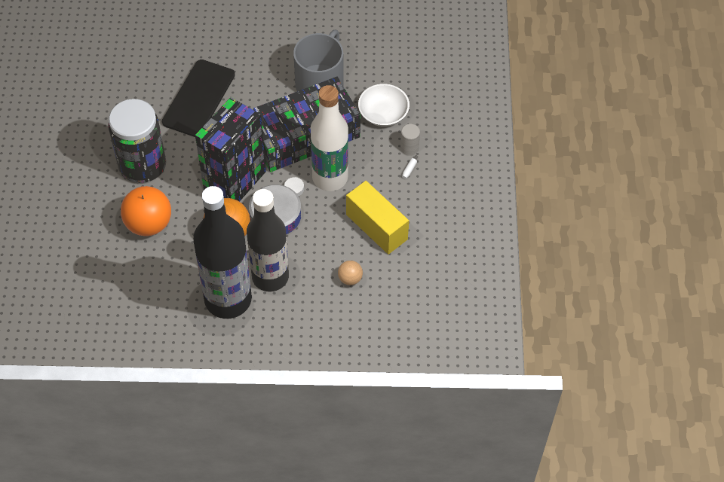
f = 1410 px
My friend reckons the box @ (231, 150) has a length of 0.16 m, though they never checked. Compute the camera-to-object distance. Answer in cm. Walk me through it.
Real size ~ 16.7 cm
Endpoints: (226, 101), (234, 199)
Apparent size = sqrt((234 - 226)**2 + (199 - 101)**2) = 98 px
Distance from the camera = focal length * real size / apparent size = 1410 * 16.7 / 98 = 240.3 cm
